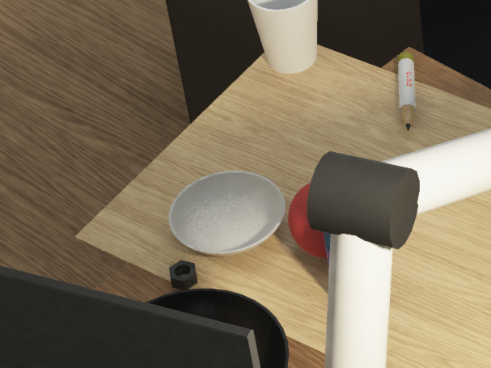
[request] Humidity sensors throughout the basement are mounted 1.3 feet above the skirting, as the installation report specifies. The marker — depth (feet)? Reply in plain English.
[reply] Measured from the camera, the marker is 7.1 feet away.
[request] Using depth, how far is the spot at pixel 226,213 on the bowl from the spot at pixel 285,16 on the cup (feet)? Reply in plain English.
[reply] In the real scene, the spot at pixel 226,213 on the bowl and the spot at pixel 285,16 on the cup are separated by 0.8 feet, point to point.
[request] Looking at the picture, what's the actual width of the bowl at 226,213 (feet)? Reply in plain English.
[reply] Width-wise, the bowl at 226,213 comes in at 0.4 feet.
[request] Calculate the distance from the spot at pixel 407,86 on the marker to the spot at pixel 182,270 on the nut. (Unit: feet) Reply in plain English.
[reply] As the crow flies, the spot at pixel 407,86 on the marker to the spot at pixel 182,270 on the nut is 1.1 feet.
